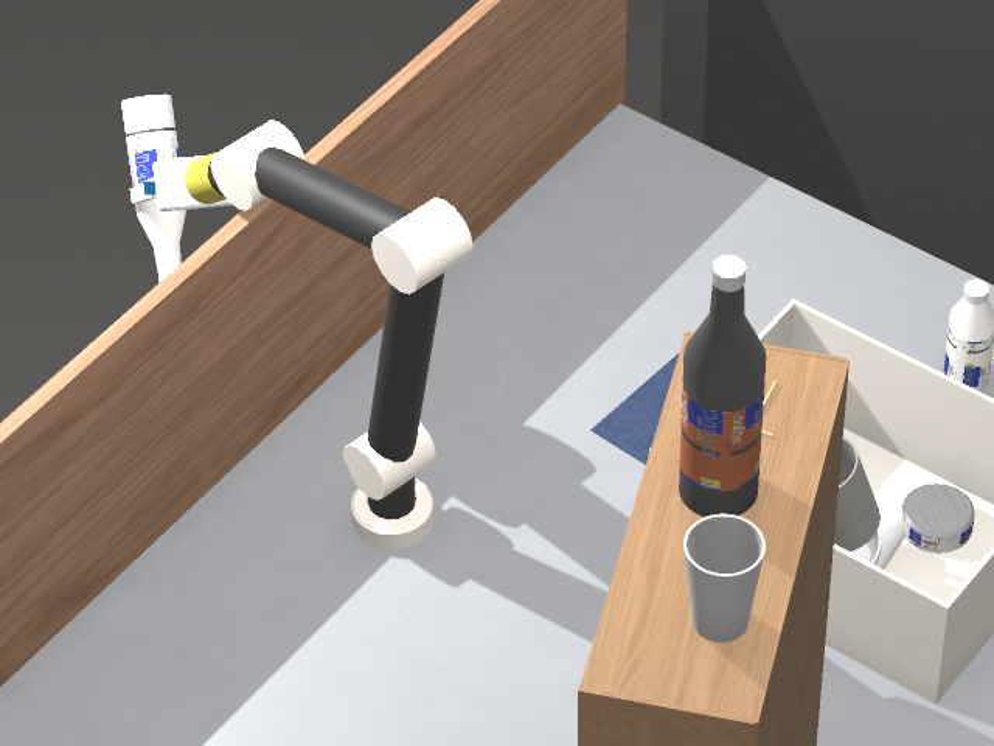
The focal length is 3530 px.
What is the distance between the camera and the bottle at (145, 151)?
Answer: Estimated at 4.2 m.
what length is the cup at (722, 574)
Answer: Maybe 0.12 m.
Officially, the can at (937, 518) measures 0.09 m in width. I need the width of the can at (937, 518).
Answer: According to the information above, 0.09 m.
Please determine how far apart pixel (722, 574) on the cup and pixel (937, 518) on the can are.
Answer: I get 1.1 m.
